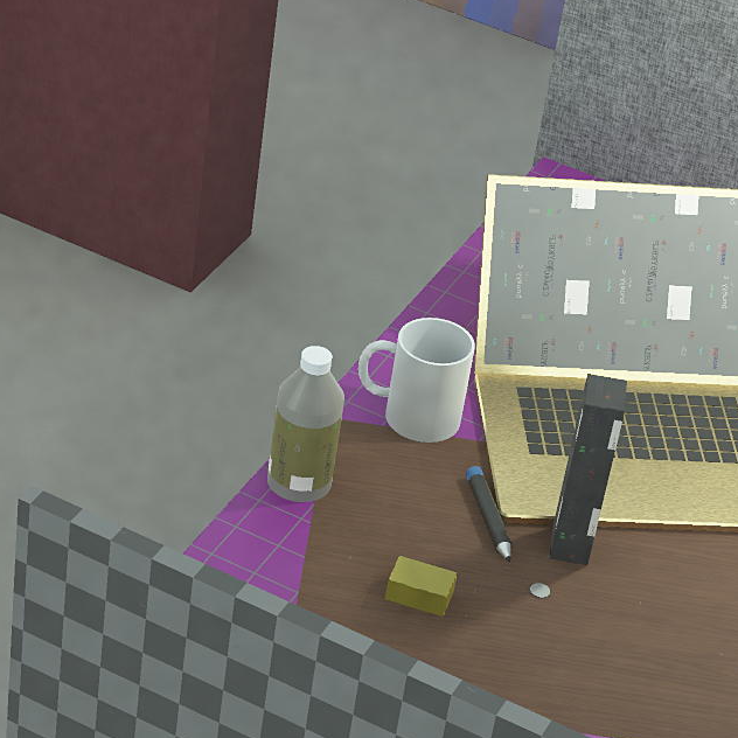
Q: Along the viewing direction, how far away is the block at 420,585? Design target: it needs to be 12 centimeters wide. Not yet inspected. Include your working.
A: Actual span ≈ 6.1 cm
Edge pixels: (390, 576), (451, 595)
Apparent span = √((451 − 390)² + (595 − 576)²) = 64 px
Focal length ≈ 2530 px
Depth = focal length × actual span / apparent span = 2530 × 6.1 / 64 = 241.1 cm
